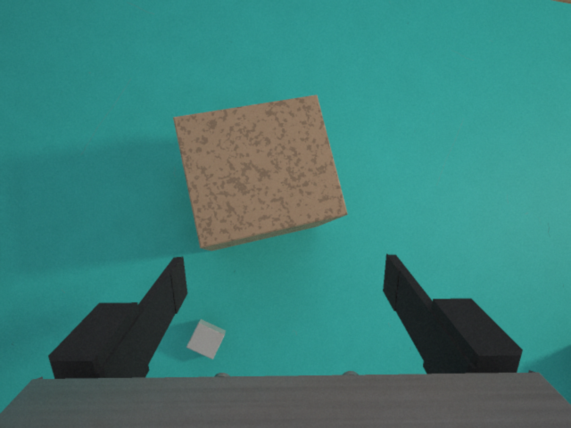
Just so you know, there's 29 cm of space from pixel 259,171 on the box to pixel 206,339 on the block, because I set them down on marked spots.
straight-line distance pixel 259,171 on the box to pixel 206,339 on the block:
29 cm
